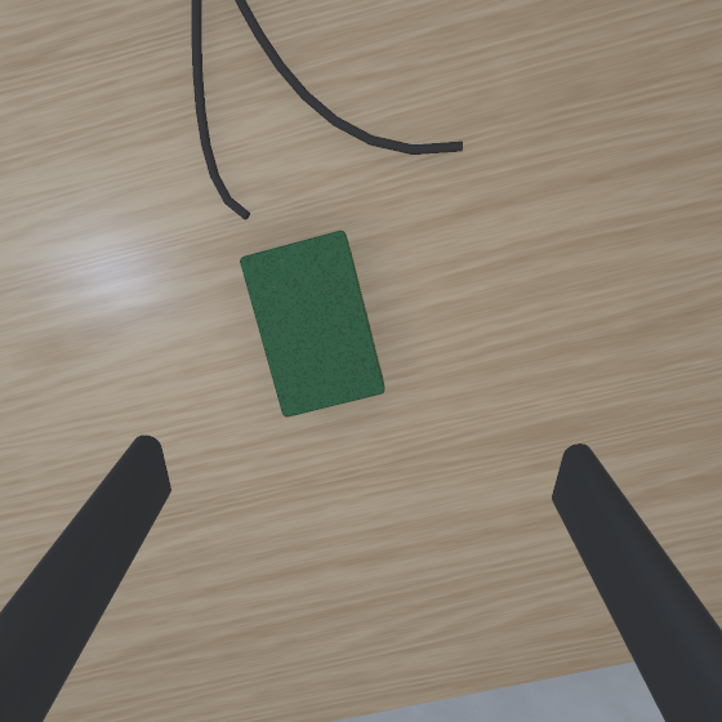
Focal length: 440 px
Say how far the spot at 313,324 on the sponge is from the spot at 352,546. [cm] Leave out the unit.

16.6

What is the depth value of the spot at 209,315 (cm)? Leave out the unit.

30.4

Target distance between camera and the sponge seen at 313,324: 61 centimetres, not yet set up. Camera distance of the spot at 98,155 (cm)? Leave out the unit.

29.4

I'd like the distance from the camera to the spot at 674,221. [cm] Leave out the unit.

28.9

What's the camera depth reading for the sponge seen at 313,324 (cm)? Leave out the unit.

26.5

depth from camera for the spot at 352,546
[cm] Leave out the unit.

31.9

